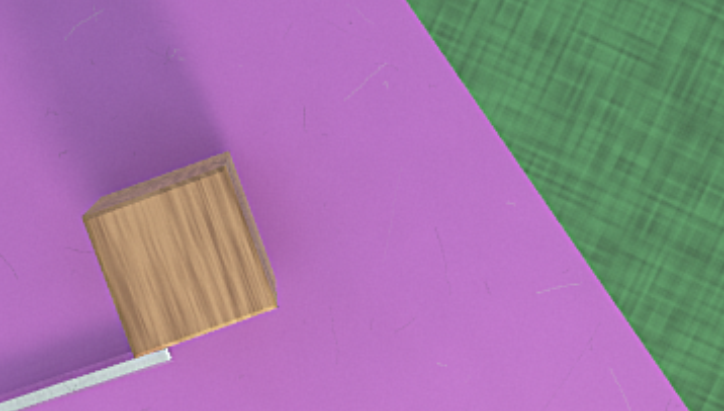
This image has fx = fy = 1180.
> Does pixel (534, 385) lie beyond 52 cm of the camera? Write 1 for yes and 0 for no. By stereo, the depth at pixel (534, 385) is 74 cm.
1
